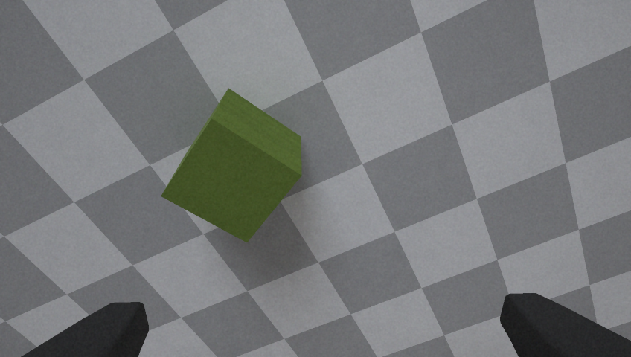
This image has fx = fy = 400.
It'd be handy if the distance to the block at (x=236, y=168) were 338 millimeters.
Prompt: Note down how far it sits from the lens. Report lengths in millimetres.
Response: ~93 millimeters

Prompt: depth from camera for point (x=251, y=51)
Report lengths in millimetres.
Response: ~104 millimeters

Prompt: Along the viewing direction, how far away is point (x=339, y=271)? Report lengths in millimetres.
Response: ~141 millimeters

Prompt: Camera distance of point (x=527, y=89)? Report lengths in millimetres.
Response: ~112 millimeters

